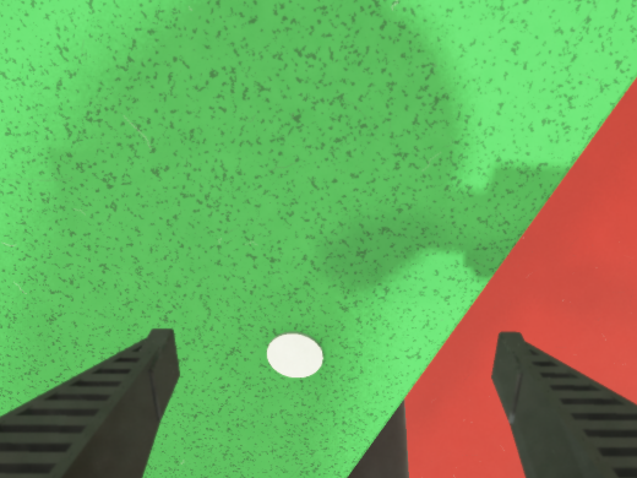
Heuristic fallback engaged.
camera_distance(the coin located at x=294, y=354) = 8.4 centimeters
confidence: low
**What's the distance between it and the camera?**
approximately 23.7 centimeters

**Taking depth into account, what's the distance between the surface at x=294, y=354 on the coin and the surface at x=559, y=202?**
approximately 82.4 centimeters

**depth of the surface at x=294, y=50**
approximately 18 centimeters

